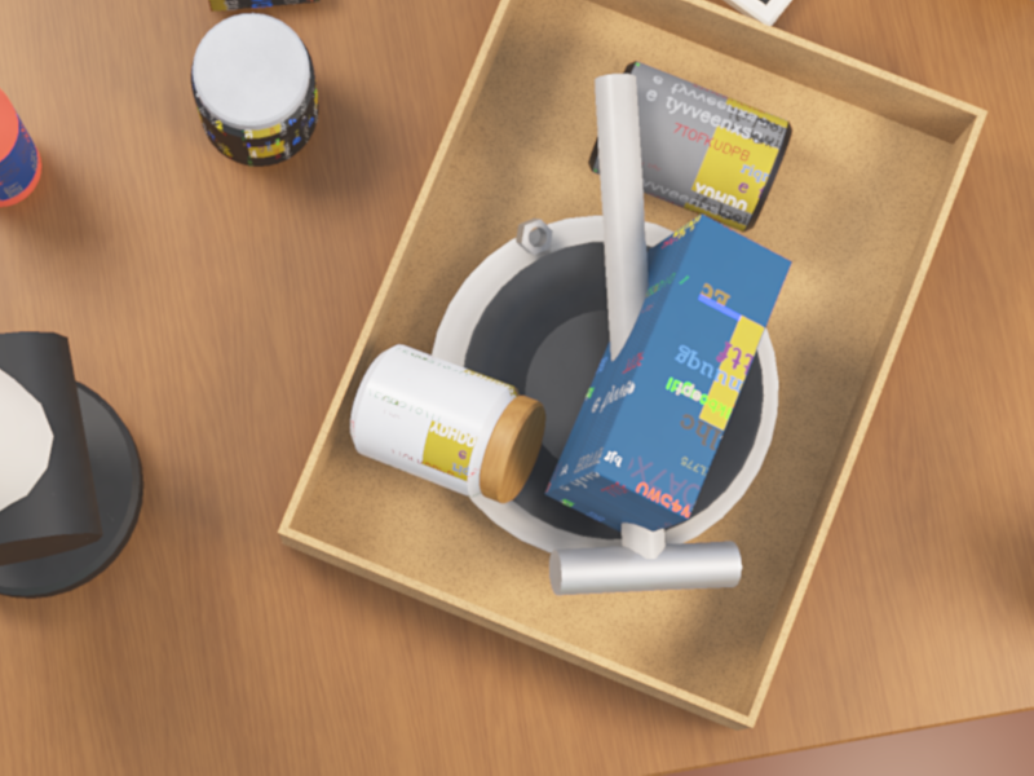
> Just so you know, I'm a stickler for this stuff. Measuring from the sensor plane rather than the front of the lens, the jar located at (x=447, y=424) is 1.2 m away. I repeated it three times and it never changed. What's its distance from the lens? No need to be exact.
Depth: 1.2 m.
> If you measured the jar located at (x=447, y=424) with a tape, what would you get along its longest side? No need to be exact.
It's 0.1 m long.
